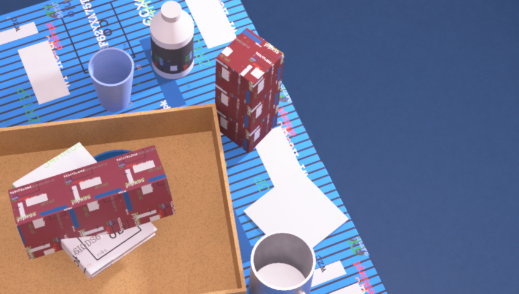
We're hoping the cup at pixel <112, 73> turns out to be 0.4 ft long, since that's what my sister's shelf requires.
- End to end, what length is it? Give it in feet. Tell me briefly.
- 0.3 ft or so.
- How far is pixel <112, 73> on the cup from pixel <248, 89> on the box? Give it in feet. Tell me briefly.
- Looks like 0.9 ft.
